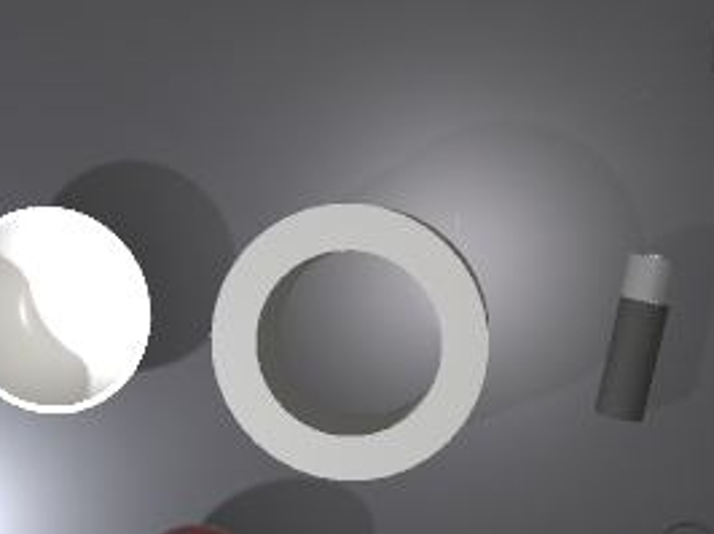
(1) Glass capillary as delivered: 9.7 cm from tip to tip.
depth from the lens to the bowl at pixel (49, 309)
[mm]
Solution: 476
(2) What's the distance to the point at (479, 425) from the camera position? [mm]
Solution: 455
